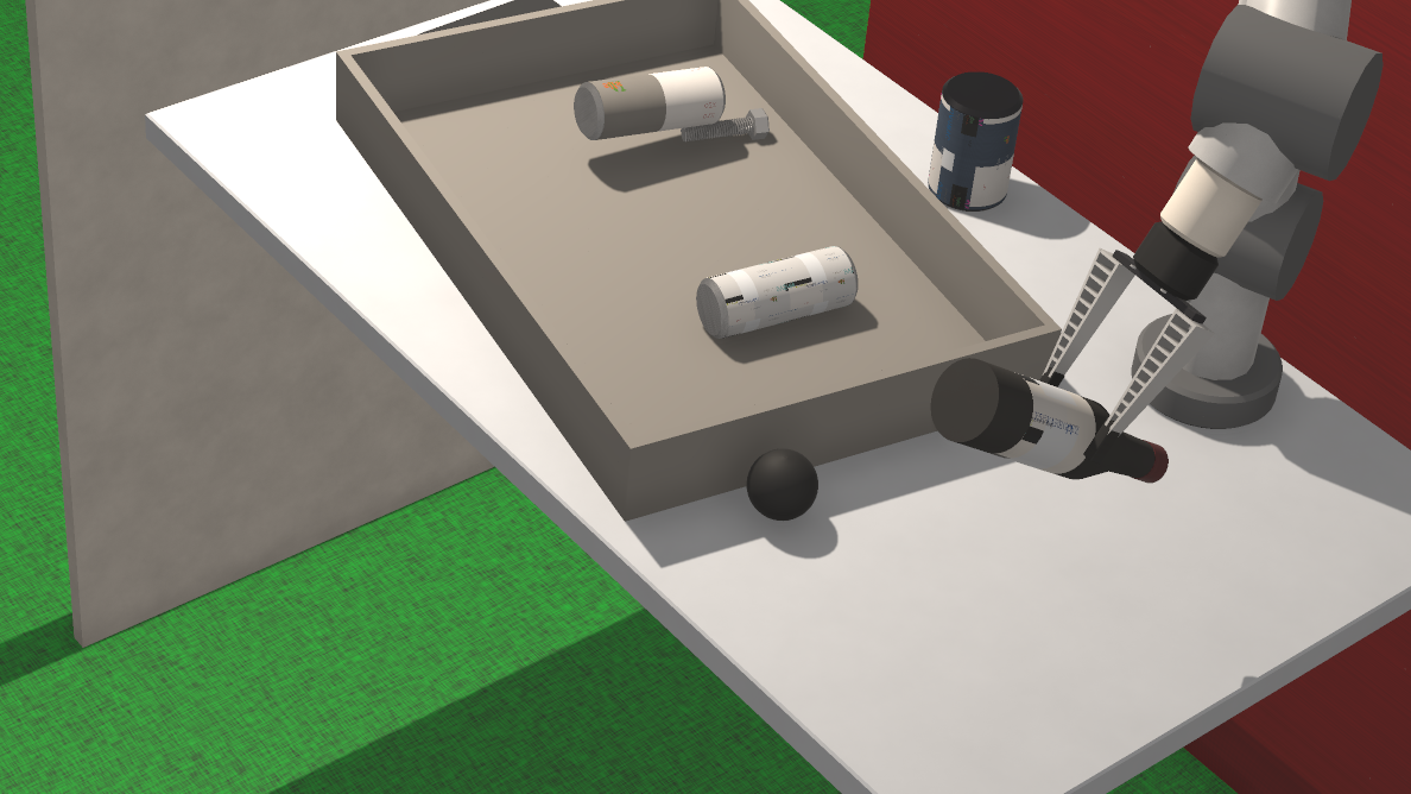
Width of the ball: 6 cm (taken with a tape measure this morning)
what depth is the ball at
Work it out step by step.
Actual span ≈ 6.0 cm (given)
Endpoints: (751, 500), (814, 468)
Apparent span = √((814 − 751)² + (500 − 468)²) = 71 px
Focal length ≈ 2860 px
Distance from the camera = focal length × actual span / apparent span = 2860 × 6.0 / 71 = 241.7 cm
